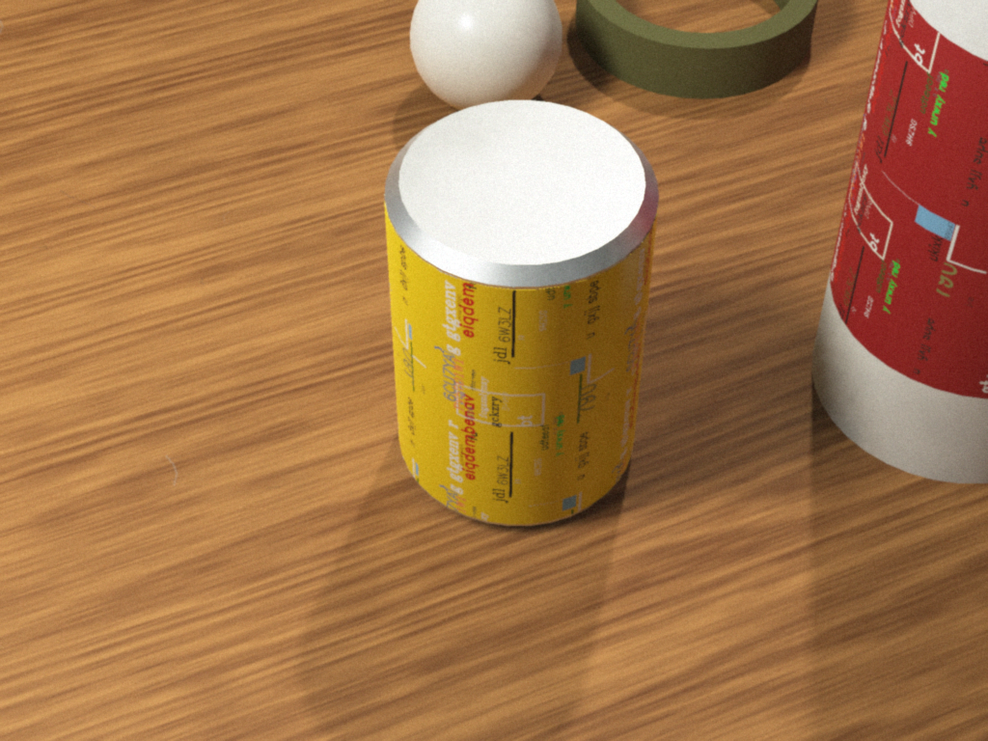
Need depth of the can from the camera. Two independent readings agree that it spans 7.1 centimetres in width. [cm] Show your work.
True size = 7.1 cm (given)
Opposite edges: (391, 313), (646, 313)
Apparent size = 646 - 391 = 255 px
Focal length ≈ 1670 px
Depth = focal length · true size / apparent size = 1670 · 7.1 / 255 = 46.5 cm
